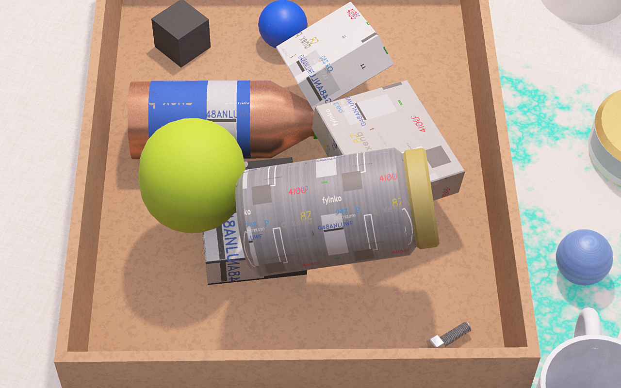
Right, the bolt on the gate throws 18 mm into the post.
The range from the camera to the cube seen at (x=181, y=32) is 996 mm.
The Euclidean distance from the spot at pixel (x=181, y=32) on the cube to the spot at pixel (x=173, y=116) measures 107 mm.
